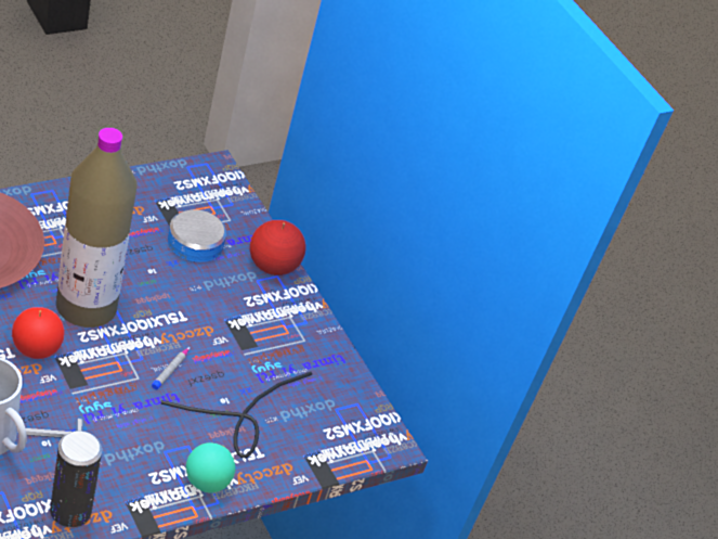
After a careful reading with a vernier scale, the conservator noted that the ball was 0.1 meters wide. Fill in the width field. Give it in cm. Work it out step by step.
True span ≈ 10.0 cm (your figure)
There's nothing to calculate: the width is 10.0 cm.
